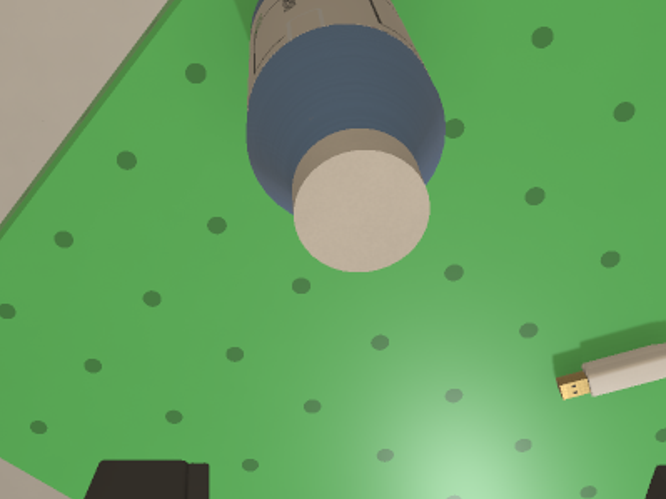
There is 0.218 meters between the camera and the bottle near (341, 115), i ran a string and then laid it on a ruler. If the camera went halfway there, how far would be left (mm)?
109 mm
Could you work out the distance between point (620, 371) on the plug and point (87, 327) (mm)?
227 mm
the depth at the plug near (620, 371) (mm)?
405 mm
